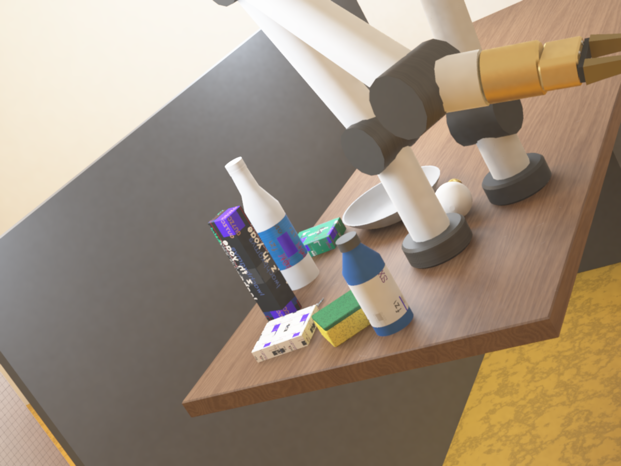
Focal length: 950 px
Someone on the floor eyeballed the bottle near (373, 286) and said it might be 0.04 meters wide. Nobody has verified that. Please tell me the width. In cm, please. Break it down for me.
Depth ≈ 121.9 cm
Opposite edges: (353, 293), (389, 272)
Size in the image = sqrt((389 - 353)^2 + (293 - 272)^2) = 42 px
True size = depth * size in the image / focal length = 121.9 * 42 / 950 = 5.4 cm
